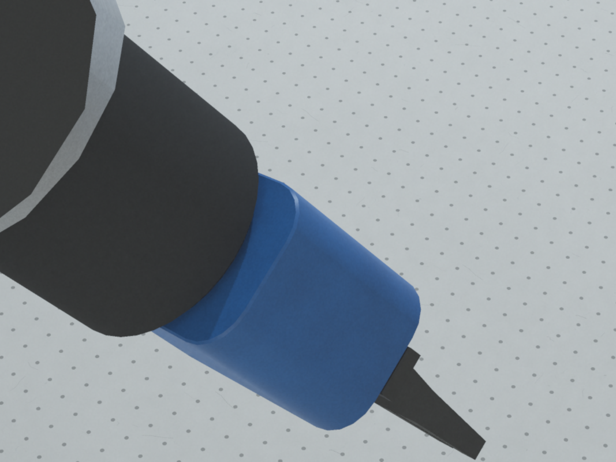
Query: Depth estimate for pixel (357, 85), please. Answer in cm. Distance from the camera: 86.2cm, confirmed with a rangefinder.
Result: 86.2
